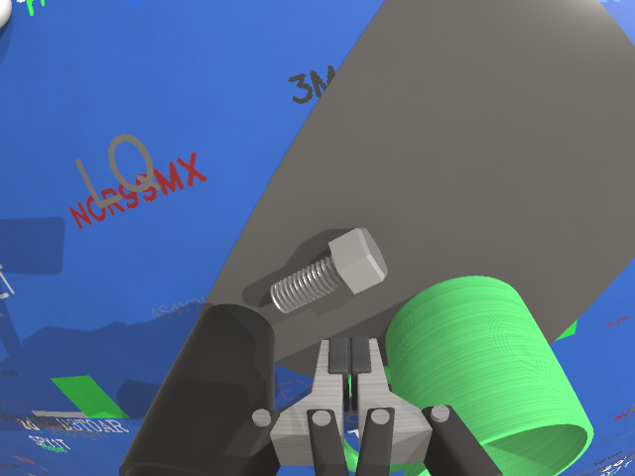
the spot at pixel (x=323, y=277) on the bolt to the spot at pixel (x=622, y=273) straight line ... 19cm
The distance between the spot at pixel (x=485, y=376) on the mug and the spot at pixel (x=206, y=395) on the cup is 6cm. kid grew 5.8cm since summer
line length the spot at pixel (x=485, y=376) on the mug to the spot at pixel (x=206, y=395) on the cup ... 6cm
